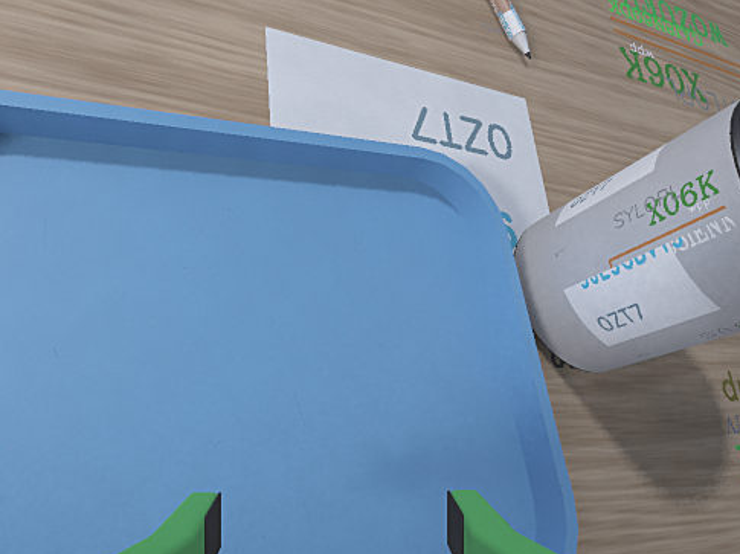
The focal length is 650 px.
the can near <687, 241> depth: 217 millimeters
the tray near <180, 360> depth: 201 millimeters
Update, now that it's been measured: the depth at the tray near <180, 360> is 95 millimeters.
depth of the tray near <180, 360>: 95 millimeters
